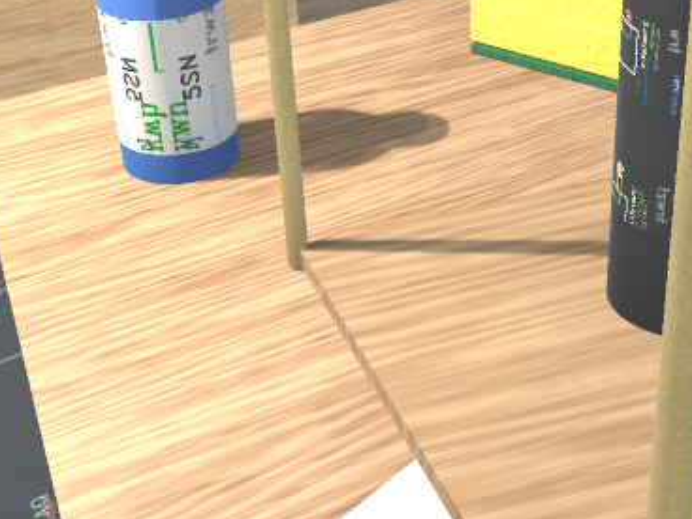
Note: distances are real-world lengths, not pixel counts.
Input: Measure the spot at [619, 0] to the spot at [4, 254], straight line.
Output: 33.9 cm
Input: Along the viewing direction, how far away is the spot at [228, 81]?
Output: 60.1 cm
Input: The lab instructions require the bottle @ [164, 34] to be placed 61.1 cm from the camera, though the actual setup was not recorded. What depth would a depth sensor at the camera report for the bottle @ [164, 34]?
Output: 56.8 cm
